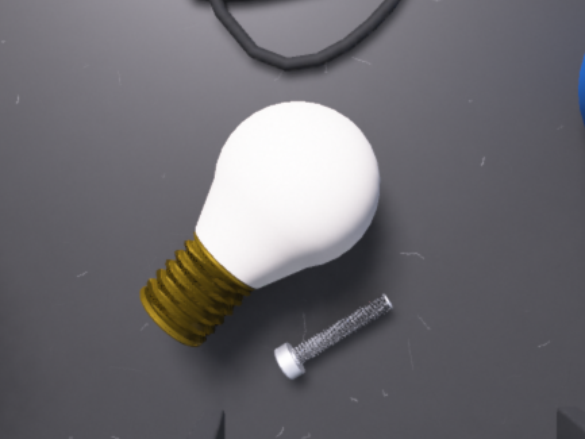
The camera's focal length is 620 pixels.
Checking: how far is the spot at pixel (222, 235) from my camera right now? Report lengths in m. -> It's about 0.17 m away.
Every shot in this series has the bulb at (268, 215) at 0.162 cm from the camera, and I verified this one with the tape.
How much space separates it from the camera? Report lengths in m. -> Roughly 0.162 m. The 0.162 cm figure must have the wrong number or unit.
